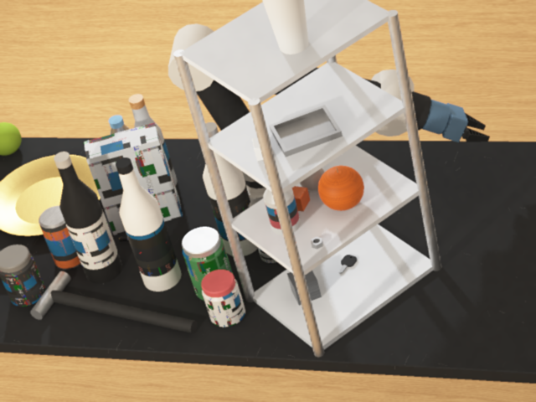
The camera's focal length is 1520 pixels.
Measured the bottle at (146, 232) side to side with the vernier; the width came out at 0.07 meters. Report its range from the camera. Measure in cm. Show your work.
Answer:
Physical size = 7.0 cm (given)
Edge pixels: (125, 230), (163, 217)
Apparent size = sqrt((163 - 125)**2 + (230 - 217)**2) = 40 px
Distance = focal length * physical size / apparent size = 1520 * 7.0 / 40 = 266.0 cm
